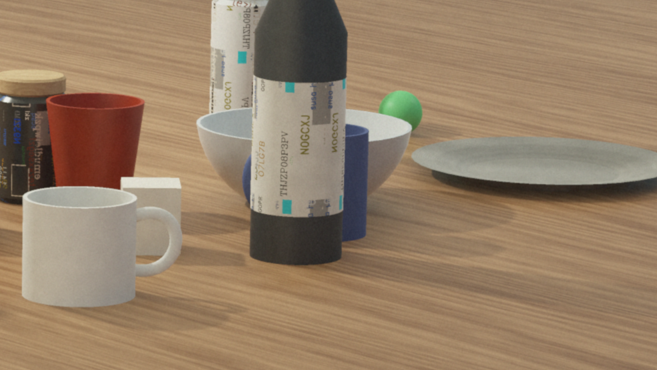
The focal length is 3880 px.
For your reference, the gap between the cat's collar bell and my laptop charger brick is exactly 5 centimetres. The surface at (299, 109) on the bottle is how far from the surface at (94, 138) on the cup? about 24 centimetres
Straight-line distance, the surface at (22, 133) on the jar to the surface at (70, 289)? about 40 centimetres
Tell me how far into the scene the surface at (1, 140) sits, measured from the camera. about 336 centimetres
